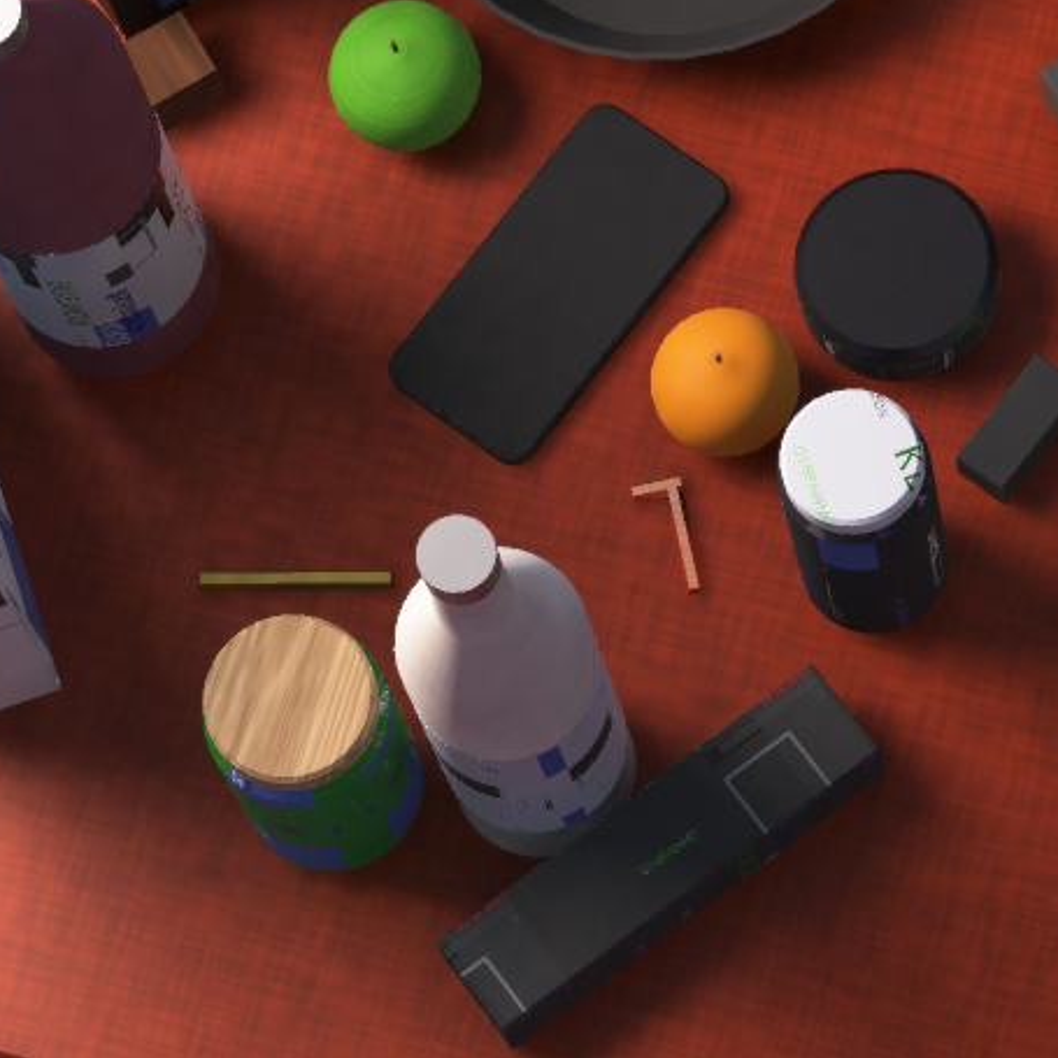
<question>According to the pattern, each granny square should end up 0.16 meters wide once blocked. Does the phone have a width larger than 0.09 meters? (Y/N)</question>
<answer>N</answer>
